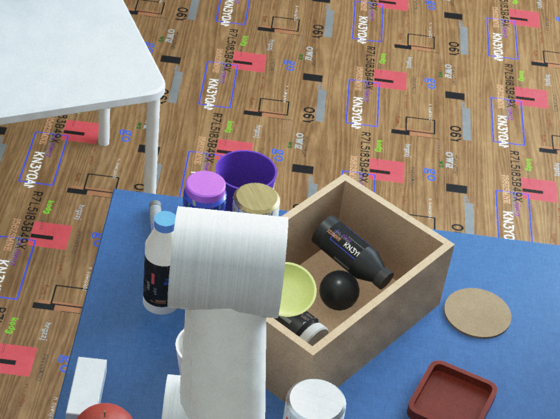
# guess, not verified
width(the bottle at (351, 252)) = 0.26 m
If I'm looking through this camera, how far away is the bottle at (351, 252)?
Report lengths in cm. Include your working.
Actual size ≈ 4.7 cm
Opposite edges: (343, 267), (364, 241)
Apparent size = √((364 − 343)² + (267 − 241)²) = 33 px
Focal length ≈ 1360 px
Depth = focal length × actual size ÷ apparent size = 1360 × 4.7 ÷ 33 = 193.7 cm
